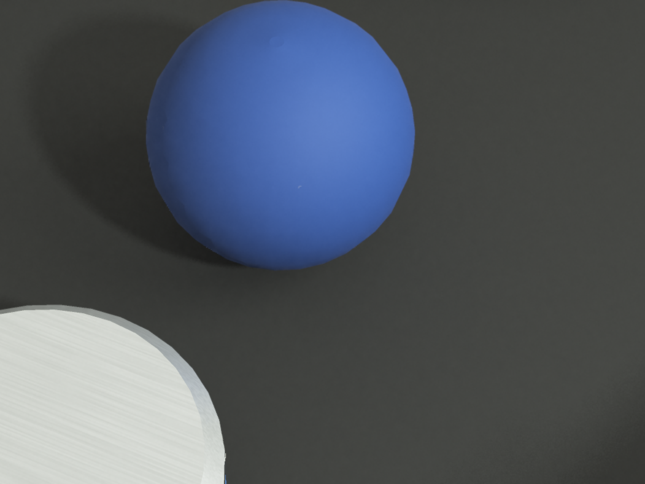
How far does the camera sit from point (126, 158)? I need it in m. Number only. 0.407
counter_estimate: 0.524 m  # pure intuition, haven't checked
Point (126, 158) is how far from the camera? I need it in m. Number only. 0.407
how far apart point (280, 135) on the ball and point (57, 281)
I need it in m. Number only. 0.084
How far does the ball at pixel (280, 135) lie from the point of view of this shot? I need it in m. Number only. 0.334
